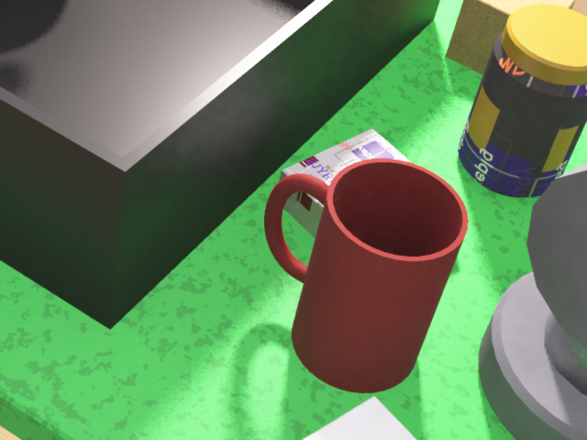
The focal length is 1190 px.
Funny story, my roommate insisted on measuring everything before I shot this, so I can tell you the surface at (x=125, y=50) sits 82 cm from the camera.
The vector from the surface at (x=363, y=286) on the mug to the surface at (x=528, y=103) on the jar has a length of 20 cm.
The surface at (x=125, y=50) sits 82 cm from the camera.
